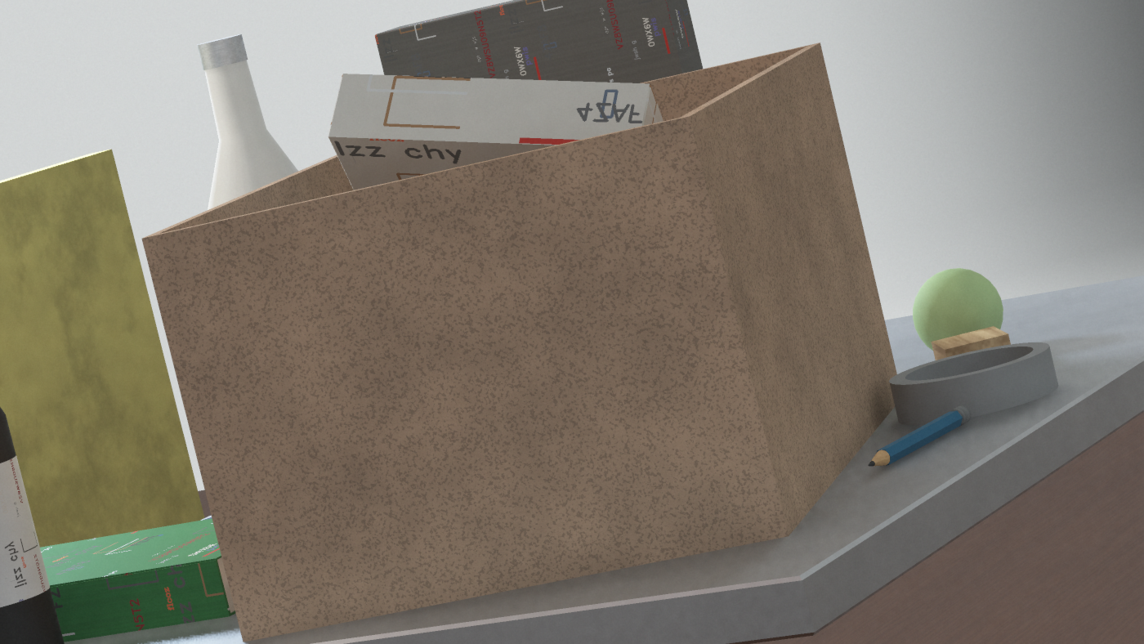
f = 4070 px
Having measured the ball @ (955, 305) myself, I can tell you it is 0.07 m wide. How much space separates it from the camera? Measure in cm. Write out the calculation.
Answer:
Physical span = 7.0 cm (given)
Opposite edges: (913, 318), (997, 291)
Span in the image = √((997 − 913)² + (318 − 291)²) = 88 px
Depth = focal length × physical span / span in the image = 4070 × 7.0 / 88 = 323.8 cm
